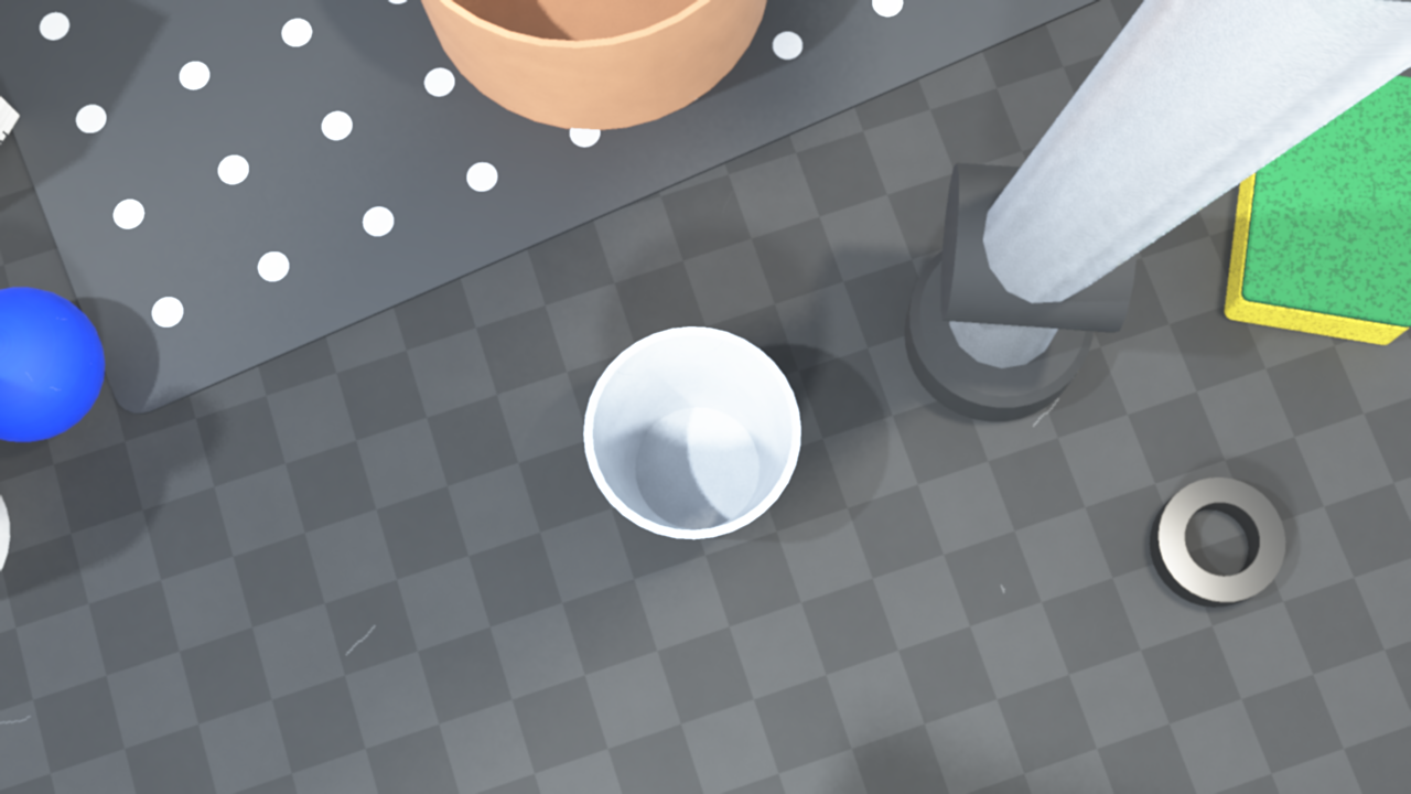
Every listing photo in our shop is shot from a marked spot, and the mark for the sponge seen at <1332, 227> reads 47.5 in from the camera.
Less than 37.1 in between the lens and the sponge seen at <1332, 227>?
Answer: no
